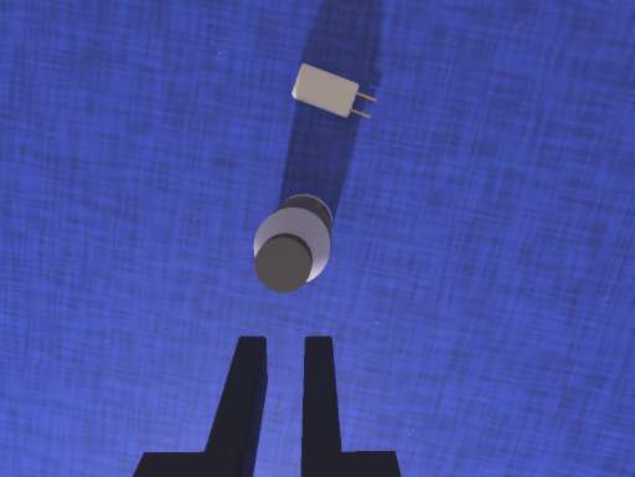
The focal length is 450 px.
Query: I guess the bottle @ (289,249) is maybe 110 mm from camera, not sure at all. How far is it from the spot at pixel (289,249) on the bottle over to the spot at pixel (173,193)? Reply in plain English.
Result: The 3D distance between the spot at pixel (289,249) on the bottle and the spot at pixel (173,193) comes to 177 mm.
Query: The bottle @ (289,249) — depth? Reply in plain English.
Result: Relative to the camera, the bottle @ (289,249) sits at a depth of 235 mm.
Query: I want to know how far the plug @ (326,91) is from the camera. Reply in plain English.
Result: The plug @ (326,91) sits 328 mm from the camera.
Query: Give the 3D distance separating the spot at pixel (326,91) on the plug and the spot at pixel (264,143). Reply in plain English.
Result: Measured in 3D, the distance from the spot at pixel (326,91) on the plug to the spot at pixel (264,143) is 66 mm.
